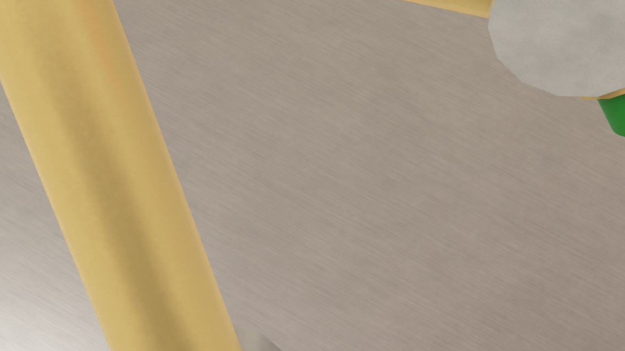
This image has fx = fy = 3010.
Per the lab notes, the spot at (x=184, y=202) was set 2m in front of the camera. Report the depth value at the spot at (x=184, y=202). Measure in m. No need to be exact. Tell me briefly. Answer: Depth: 2m.
